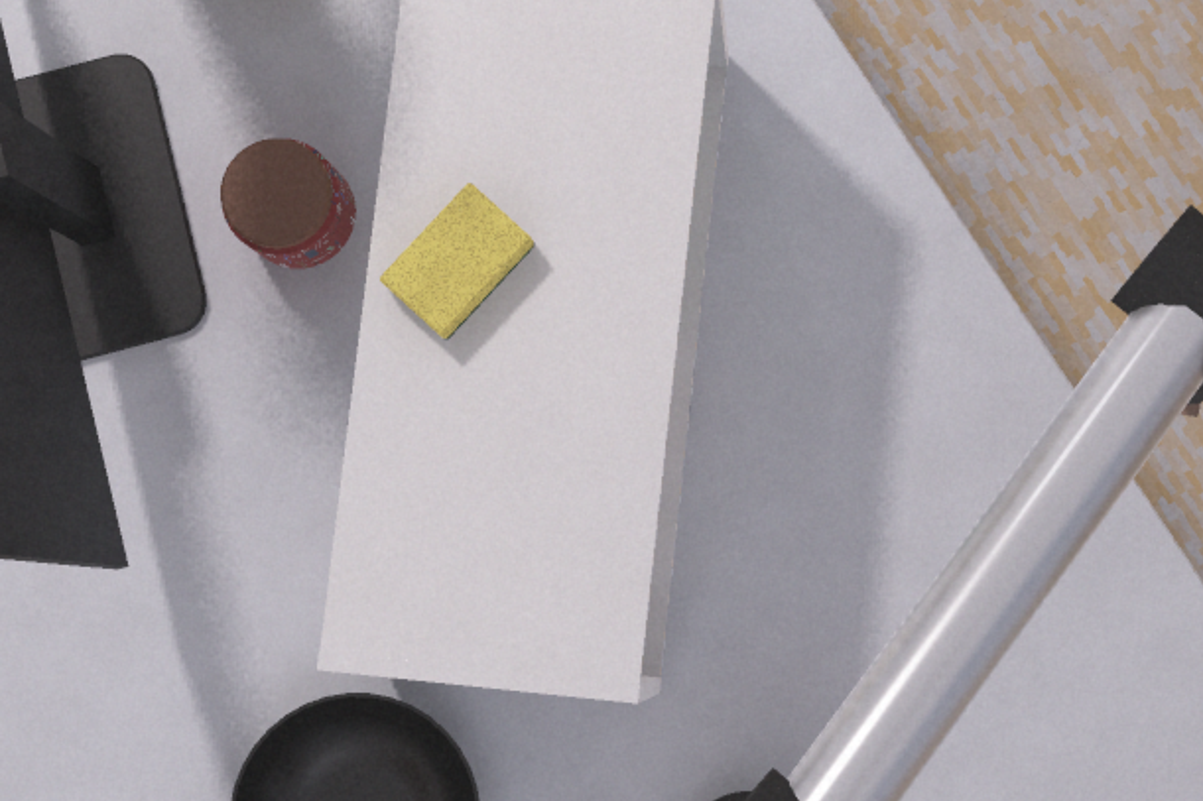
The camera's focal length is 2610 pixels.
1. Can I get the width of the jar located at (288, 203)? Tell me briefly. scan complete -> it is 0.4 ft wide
Width-wise, the jar located at (288, 203) comes in at 0.4 ft.
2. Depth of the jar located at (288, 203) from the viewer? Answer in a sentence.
The range from the camera to the jar located at (288, 203) is 6.9 ft.
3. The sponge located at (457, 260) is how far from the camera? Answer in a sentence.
The sponge located at (457, 260) has a depth from the camera of 6.2 ft.
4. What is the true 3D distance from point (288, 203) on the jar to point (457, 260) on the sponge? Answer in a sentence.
The direct distance between point (288, 203) on the jar and point (457, 260) on the sponge works out to 1 ft.
